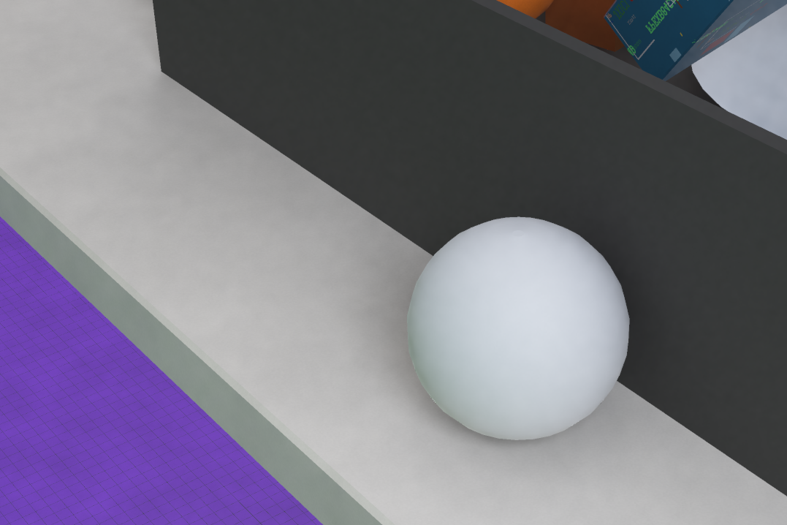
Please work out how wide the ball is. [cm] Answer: Roughly 7.2 cm.
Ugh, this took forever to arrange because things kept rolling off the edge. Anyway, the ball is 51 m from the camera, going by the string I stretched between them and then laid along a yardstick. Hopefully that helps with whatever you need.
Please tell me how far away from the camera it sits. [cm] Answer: I think there's been a mix-up: it looks like 51.2 cm, not 51 m.
